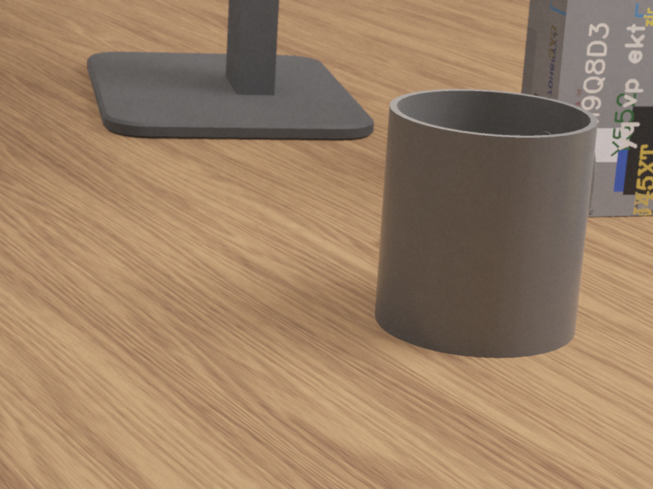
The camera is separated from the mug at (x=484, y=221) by 70.6 centimeters.
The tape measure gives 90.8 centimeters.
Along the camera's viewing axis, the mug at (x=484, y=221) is 90.8 centimeters out.
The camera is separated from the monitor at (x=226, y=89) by 147.1 centimeters.
